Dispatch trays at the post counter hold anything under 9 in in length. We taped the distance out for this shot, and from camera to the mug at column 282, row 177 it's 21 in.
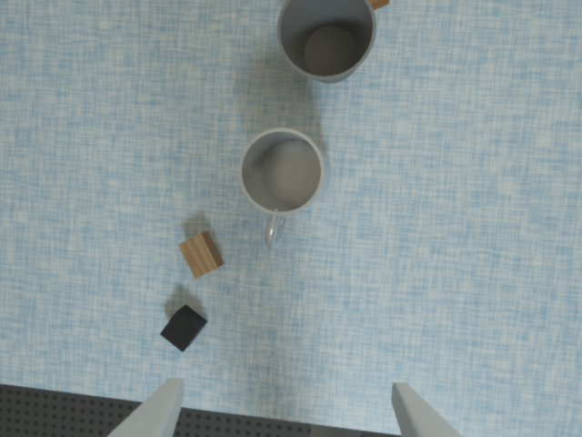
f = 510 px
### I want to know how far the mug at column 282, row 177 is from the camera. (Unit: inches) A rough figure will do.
21 in

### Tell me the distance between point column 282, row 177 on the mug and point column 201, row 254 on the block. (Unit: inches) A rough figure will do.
About 5 in

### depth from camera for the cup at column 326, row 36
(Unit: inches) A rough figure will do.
About 20 in

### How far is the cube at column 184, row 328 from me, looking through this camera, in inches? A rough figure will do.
About 21 in

